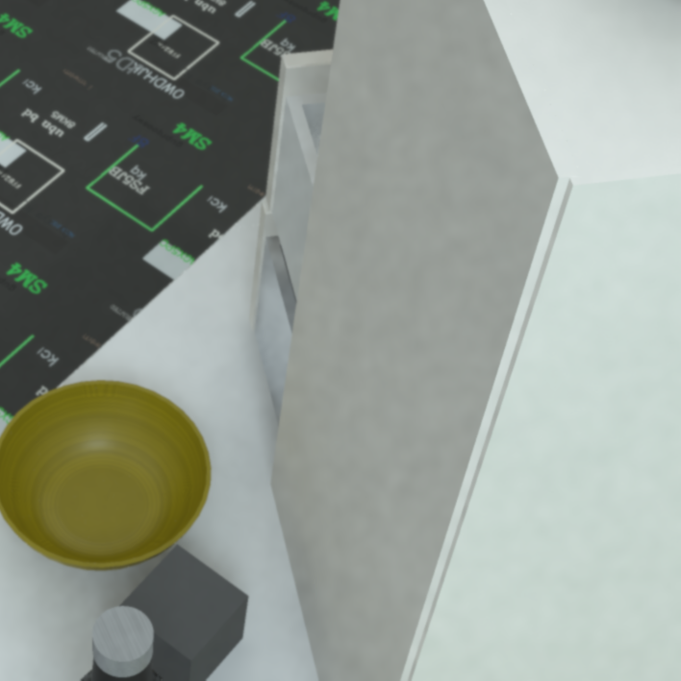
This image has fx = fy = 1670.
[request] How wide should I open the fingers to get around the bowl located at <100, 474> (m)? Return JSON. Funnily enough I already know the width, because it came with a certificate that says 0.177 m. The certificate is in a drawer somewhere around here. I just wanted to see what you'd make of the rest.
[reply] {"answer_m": 0.177}
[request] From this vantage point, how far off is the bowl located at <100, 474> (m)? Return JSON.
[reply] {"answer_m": 1.48}
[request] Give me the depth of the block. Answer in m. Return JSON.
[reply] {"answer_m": 1.323}
